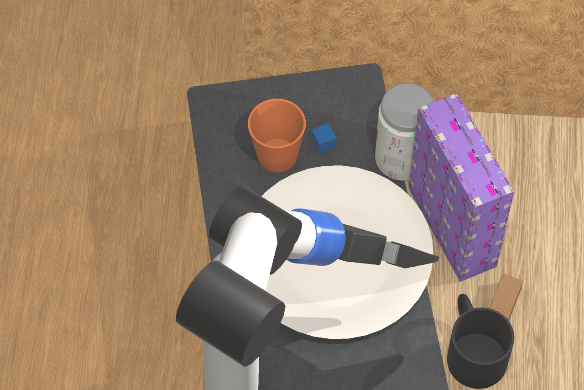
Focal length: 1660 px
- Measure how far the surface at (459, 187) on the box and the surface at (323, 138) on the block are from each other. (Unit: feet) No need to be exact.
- about 1 ft
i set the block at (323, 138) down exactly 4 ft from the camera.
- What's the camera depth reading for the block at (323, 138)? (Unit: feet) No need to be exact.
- 4 ft
